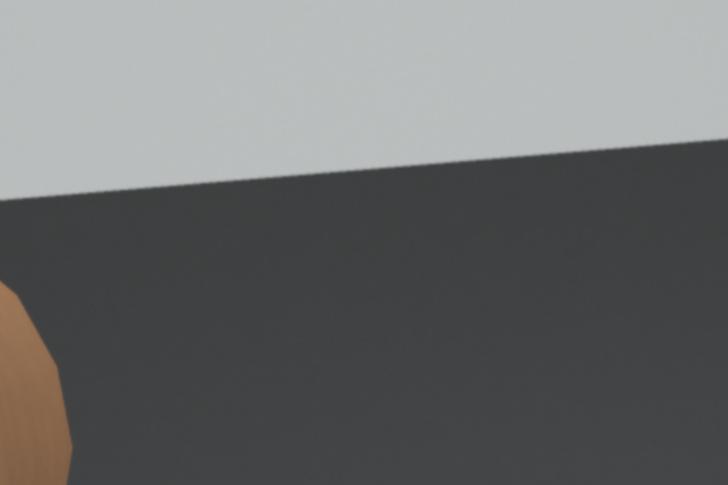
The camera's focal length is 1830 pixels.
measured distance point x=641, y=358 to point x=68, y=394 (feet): 4
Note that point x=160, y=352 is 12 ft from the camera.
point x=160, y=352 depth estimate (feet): 12
